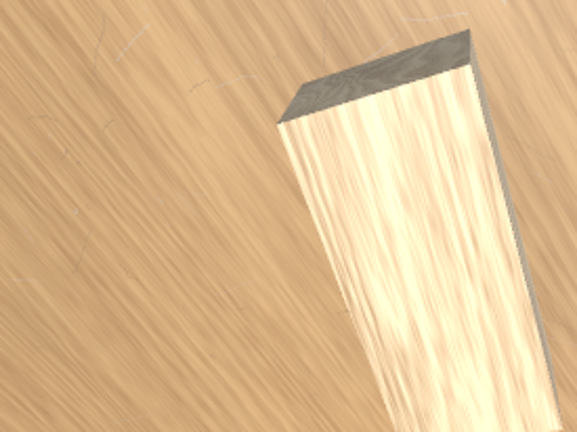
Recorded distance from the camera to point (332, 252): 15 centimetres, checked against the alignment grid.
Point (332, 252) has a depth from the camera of 15 centimetres.
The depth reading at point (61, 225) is 19.4 centimetres.
